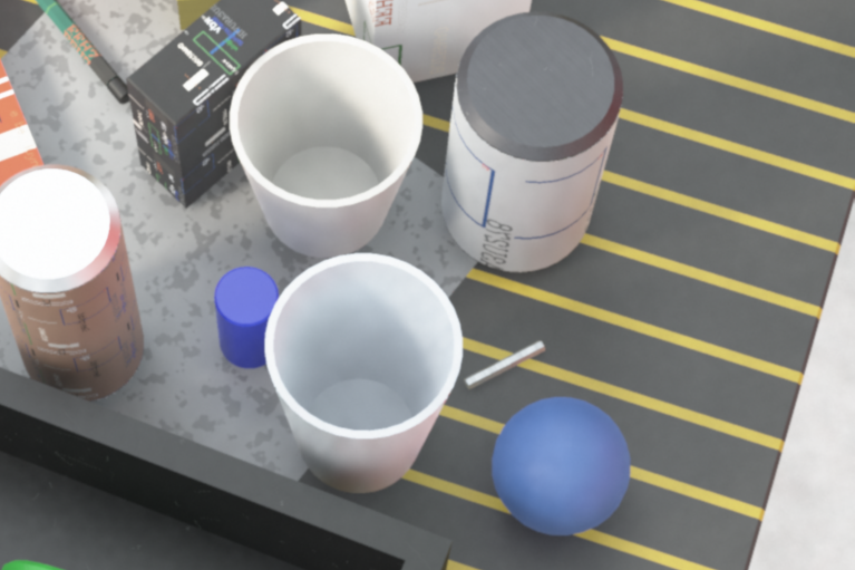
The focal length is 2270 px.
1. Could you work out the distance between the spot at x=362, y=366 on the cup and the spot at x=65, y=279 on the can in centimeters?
16.3 cm
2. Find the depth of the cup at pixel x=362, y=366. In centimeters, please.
96.2 cm
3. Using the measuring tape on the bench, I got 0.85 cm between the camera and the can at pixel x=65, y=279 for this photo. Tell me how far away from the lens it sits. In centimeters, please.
0.85 cm can't be right. It looks like about 85 cm.
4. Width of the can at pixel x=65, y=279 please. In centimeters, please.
5.1 cm
